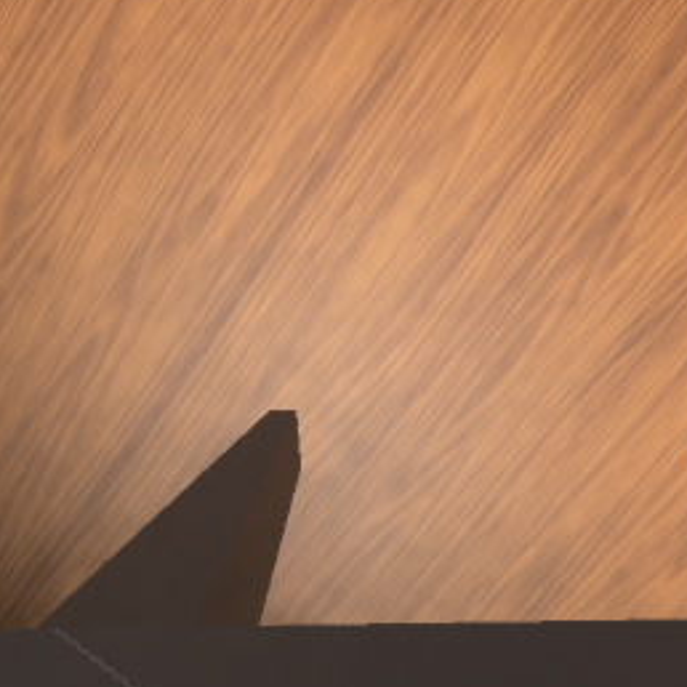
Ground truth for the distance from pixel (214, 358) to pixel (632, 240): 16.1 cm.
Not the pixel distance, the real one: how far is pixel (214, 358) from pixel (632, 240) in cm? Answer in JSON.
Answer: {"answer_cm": 16.1}
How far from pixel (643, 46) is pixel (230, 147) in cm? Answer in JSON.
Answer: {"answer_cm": 14.6}
